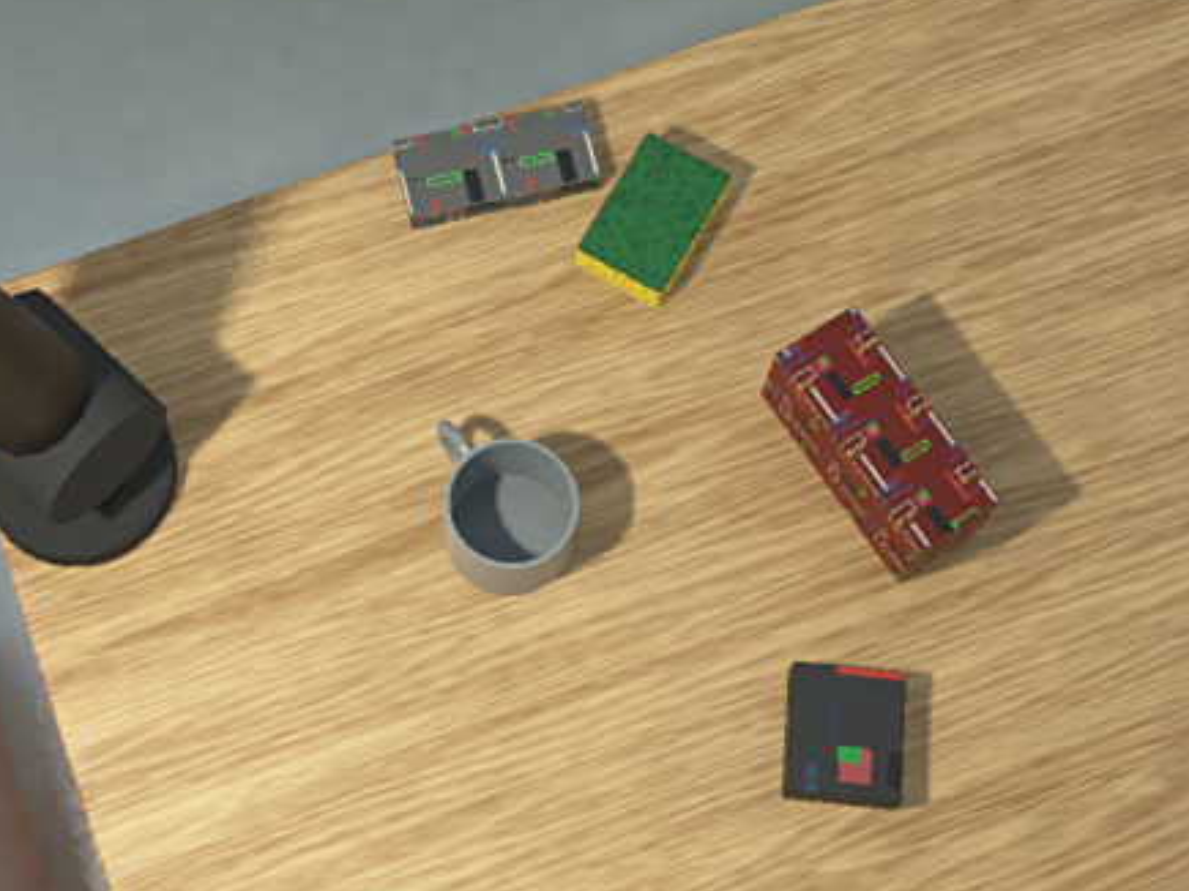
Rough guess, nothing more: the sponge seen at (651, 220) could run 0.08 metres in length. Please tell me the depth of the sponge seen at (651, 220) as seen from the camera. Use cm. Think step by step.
Physical size: about 11.0 cm
Edges: (612, 284), (692, 153)
Size in pixels = sqrt((692 - 612)^2 + (284 - 153)^2) = 153 px
Focal length: about 2520 px
Distance from the camera = focal length * physical size / size in pixels = 2520 * 11.0 / 153 = 181.2 cm
